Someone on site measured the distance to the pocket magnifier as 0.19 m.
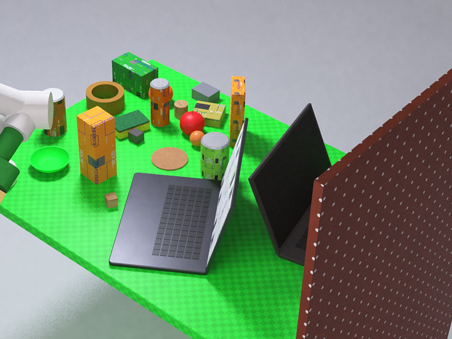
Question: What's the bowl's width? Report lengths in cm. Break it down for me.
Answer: Distance ≈ 261.7 cm
Edges: (29, 159), (69, 159)
Apparent span = 69 − 29 = 40 px
Focal length ≈ 1000 px
Actual span = distance × apparent span / focal length = 261.7 × 40 / 1000 = 10.5 cm
